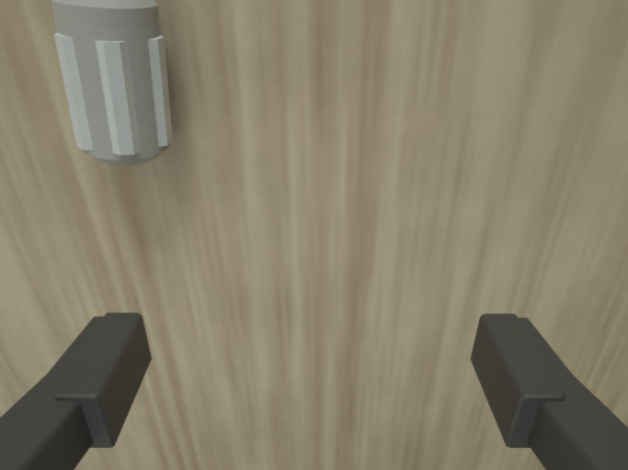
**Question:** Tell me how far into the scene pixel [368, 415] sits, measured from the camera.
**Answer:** Approximately 215 mm.

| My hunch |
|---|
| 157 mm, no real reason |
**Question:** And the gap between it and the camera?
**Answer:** Approximately 215 mm.

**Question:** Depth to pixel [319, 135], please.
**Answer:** Approximately 144 mm.

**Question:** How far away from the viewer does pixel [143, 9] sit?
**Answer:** Approximately 110 mm.

